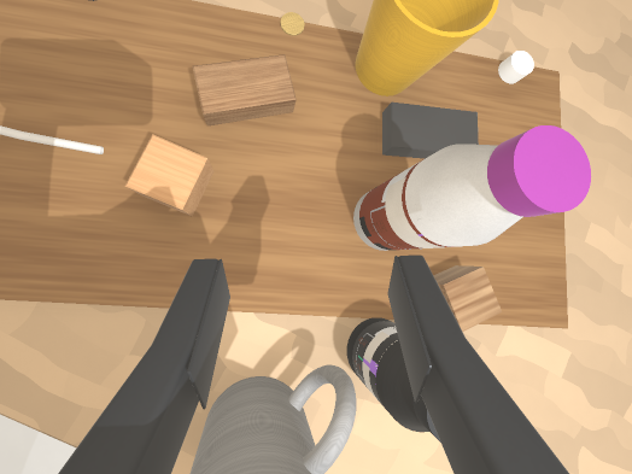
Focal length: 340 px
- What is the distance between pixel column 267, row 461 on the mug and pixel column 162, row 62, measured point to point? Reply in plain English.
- It's about 25.6 centimetres.
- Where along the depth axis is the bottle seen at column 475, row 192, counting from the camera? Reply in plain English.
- Somewhere near 13 centimetres.
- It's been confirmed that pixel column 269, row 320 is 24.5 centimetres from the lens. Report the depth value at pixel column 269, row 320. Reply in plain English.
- That's given as 24.5 centimetres.
